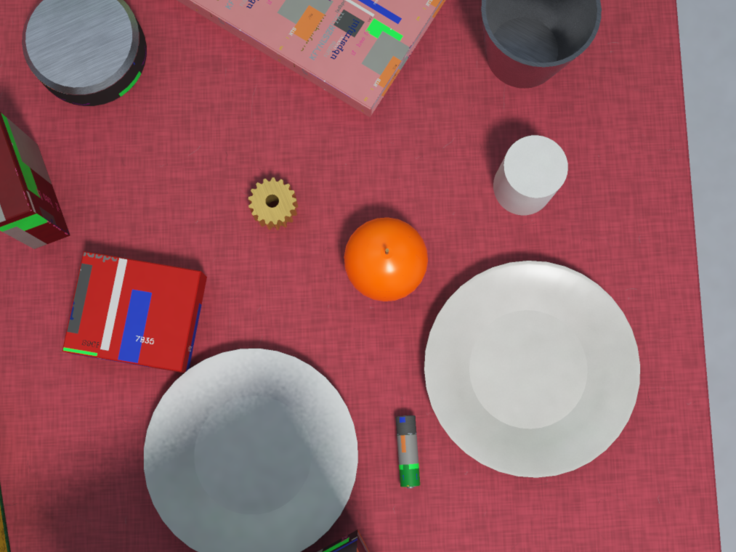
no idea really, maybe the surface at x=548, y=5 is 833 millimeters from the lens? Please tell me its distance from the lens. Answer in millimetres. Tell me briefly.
Depth: 747 millimeters.
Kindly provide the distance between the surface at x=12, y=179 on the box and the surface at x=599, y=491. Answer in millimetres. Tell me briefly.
I get 460 millimeters.
